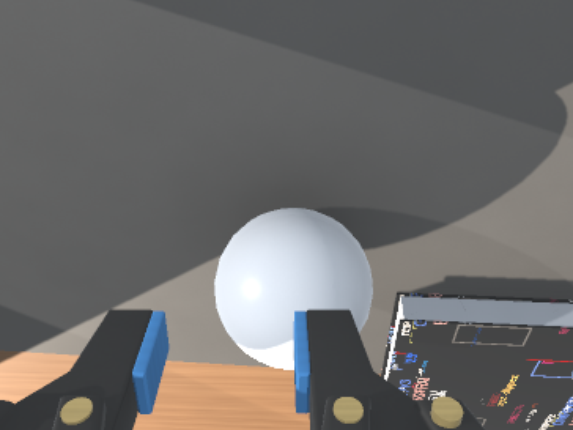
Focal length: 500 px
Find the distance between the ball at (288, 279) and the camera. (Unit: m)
around 0.155 meters
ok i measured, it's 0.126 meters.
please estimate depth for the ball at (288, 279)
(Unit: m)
0.126 meters
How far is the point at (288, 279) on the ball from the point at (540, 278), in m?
around 0.099 meters
